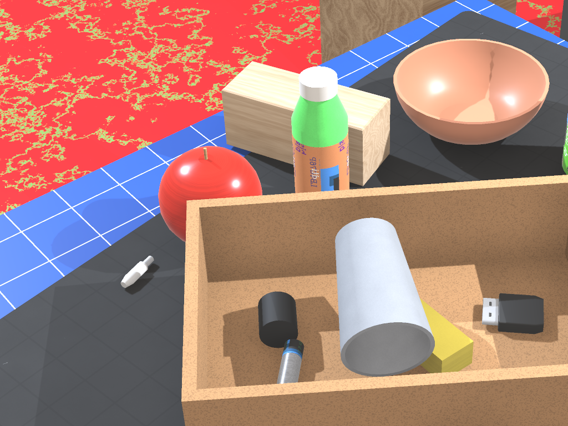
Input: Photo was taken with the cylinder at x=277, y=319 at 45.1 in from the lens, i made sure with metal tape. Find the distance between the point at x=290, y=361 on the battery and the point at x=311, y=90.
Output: About 11.1 in
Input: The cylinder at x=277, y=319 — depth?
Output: 45.1 in
